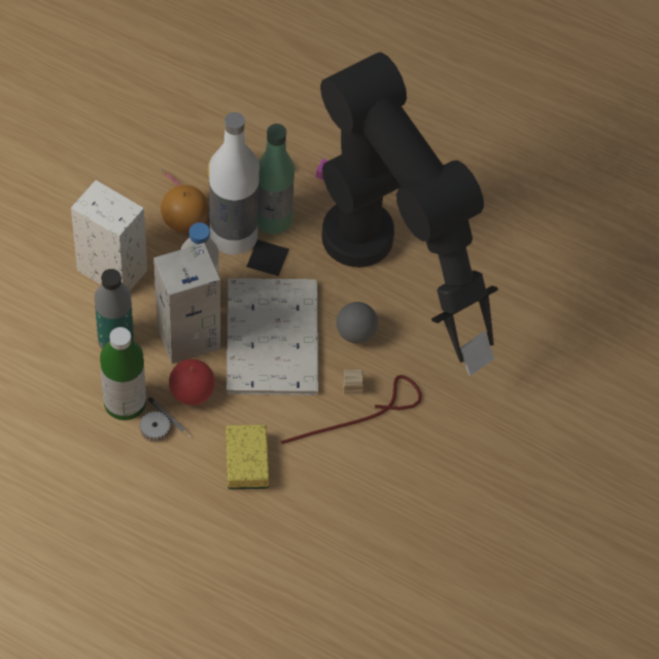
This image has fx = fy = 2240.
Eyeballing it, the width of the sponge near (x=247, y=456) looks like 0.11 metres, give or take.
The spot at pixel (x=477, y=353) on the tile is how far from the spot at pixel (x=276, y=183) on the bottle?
Around 0.41 metres.
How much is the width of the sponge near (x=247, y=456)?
Around 0.06 metres across.
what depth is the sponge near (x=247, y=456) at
It's about 3.31 metres away.
